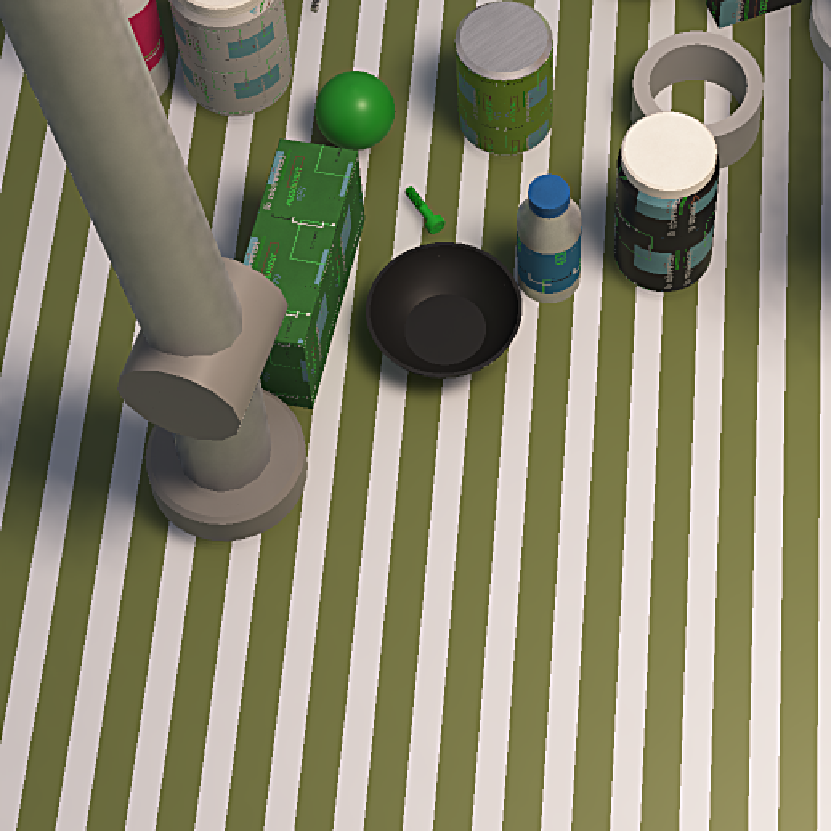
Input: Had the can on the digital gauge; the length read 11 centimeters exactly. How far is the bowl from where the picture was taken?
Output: That's 189 centimeters.
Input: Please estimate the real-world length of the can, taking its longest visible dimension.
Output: It's 11 centimeters, as stated.
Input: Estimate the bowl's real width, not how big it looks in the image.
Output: 10 centimeters
